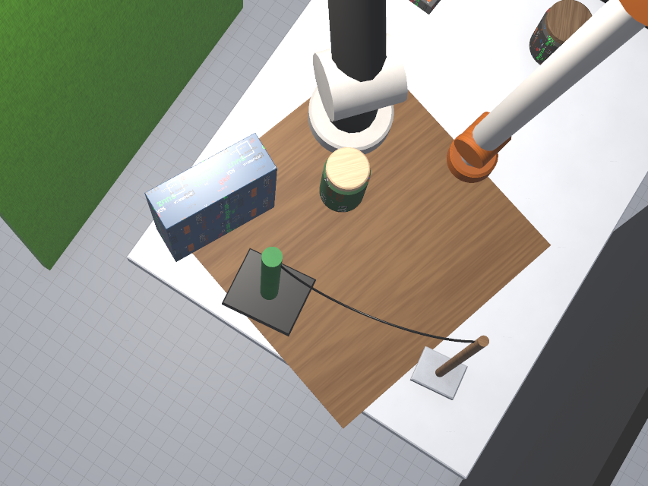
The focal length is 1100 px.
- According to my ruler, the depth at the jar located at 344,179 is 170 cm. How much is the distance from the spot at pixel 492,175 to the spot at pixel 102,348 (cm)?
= 125
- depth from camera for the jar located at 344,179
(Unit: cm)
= 170
